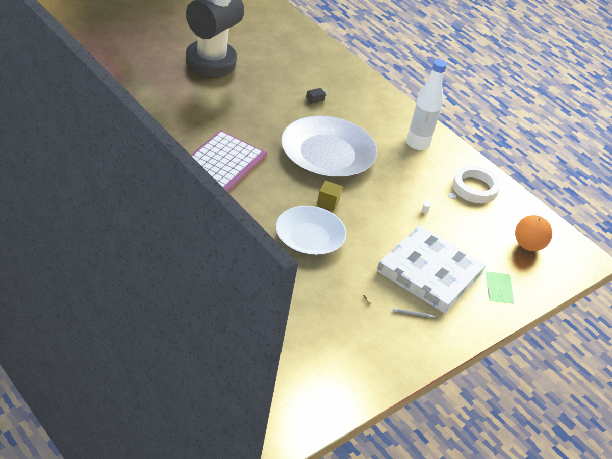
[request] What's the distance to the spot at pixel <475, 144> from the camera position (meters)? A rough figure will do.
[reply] Roughly 3.6 metres.
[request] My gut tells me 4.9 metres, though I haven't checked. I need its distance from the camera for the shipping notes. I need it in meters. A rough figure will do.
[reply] Roughly 3.6 metres.
